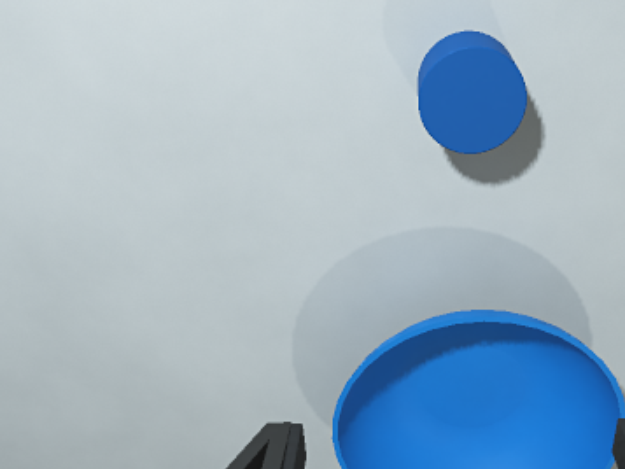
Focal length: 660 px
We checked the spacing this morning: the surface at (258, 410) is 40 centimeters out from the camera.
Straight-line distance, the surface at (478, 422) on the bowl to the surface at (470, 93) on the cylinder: 20.7 centimeters.
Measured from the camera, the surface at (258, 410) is 40 centimeters away.
